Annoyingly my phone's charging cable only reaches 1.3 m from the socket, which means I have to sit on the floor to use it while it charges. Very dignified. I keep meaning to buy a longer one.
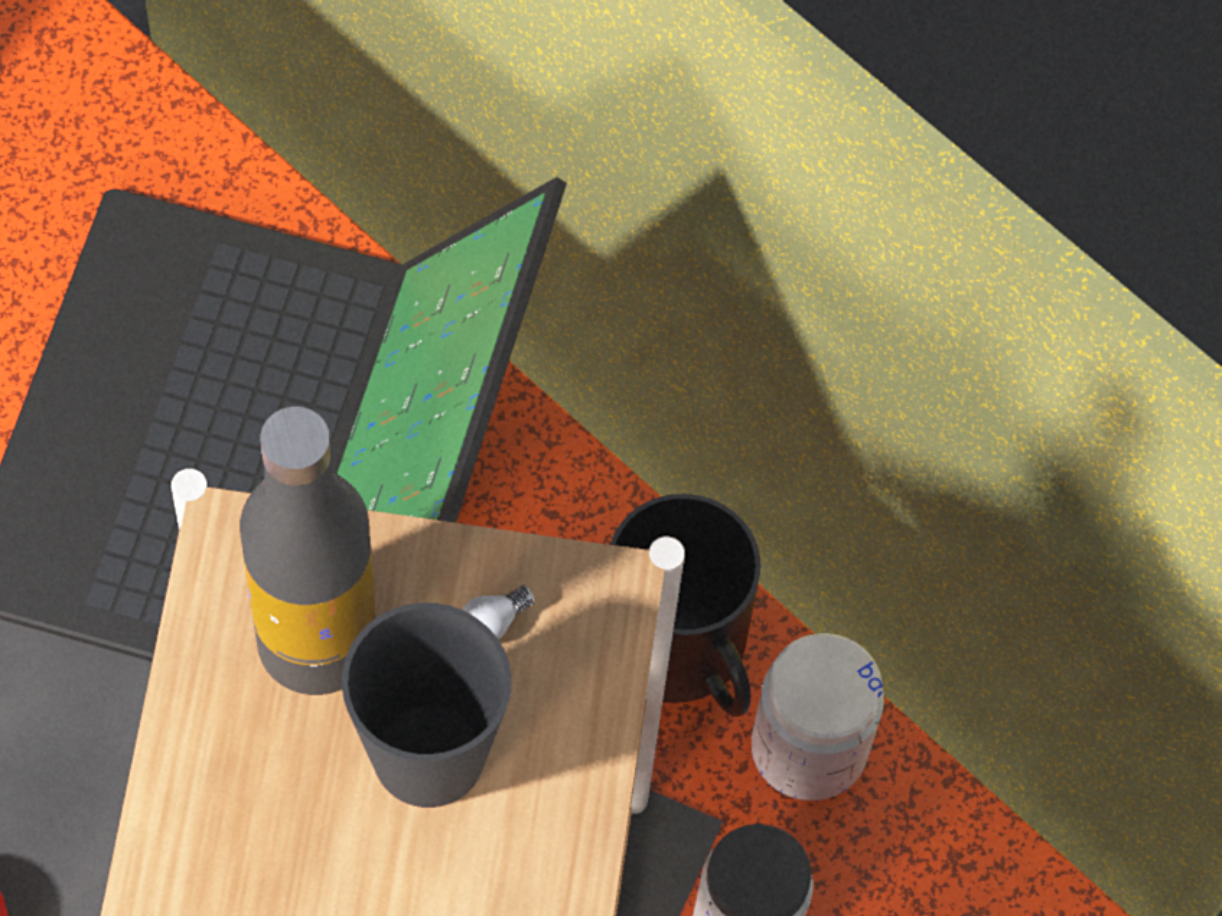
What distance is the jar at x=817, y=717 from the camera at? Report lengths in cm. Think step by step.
Actual span ≈ 7.0 cm
Edges: (761, 699), (875, 734)
Span in pixels = √((875 - 761)² + (734 - 699)²) = 119 px
Focal length ≈ 3400 px
Distance = focal length · actual span / span in pixels = 3400 · 7.0 / 119 = 200.0 cm
